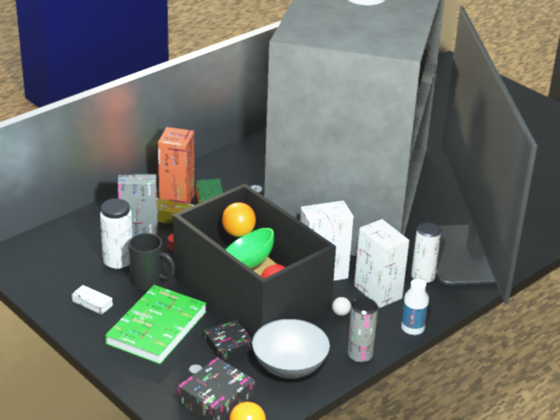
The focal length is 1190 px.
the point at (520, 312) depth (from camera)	3.88 m
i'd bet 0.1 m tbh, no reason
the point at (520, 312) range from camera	3.88 m
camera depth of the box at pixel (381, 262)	2.52 m
